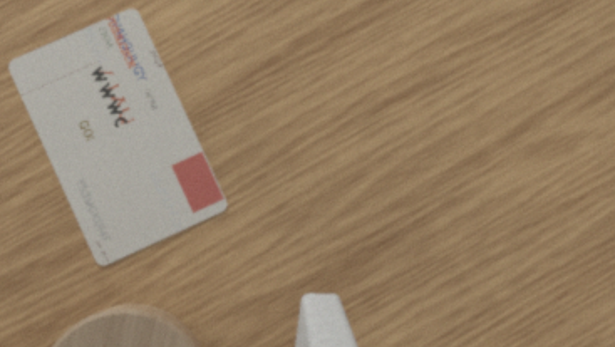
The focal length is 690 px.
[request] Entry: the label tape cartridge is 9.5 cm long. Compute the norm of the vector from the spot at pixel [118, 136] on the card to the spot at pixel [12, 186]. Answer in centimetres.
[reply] ~4.4 cm
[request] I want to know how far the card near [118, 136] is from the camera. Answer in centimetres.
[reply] ~25.6 cm
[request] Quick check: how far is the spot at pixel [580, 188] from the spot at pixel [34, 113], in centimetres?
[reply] ~21.3 cm
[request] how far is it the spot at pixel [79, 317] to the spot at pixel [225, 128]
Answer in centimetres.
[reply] ~9 cm
